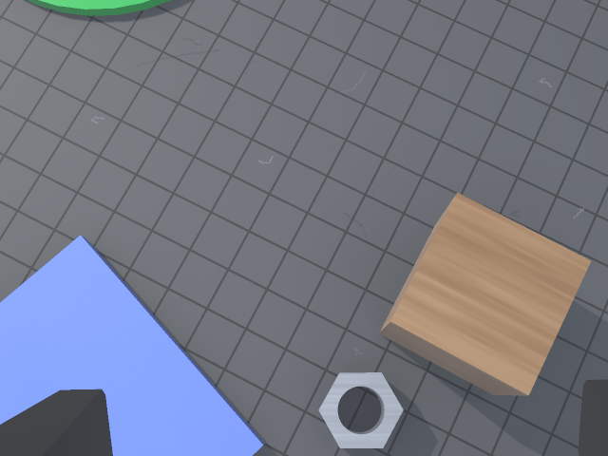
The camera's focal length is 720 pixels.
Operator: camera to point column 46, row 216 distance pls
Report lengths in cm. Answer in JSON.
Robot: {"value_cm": 21.3}
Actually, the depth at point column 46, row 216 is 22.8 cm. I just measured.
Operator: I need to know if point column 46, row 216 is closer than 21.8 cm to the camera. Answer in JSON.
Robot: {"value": false}
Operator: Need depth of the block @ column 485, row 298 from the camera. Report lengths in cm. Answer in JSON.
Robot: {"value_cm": 18.1}
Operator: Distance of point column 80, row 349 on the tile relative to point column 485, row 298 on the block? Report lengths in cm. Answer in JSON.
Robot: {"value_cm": 11.6}
